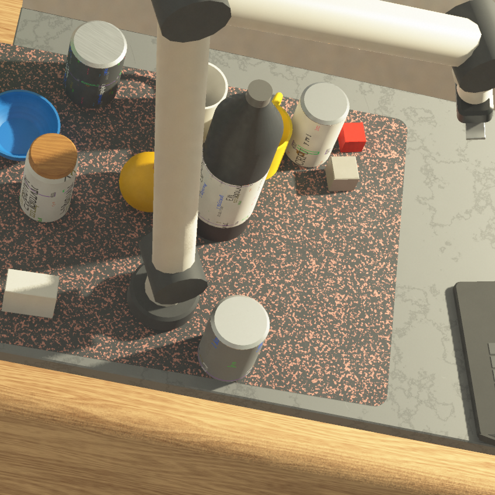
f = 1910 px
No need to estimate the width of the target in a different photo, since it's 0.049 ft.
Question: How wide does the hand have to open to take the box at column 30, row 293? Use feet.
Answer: ~0.2 ft

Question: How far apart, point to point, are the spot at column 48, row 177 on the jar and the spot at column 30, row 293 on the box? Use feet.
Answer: ~0.5 ft

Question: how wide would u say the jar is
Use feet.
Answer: ~0.2 ft

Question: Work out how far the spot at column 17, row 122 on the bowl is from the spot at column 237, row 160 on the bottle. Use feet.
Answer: ~1.2 ft

